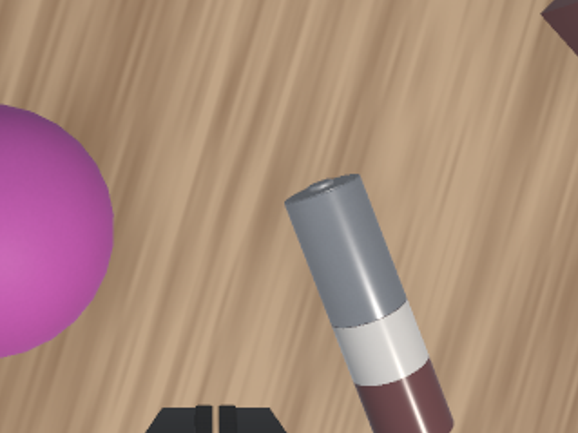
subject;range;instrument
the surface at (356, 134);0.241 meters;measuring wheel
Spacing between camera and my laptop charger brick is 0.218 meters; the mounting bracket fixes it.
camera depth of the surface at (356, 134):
0.241 meters.
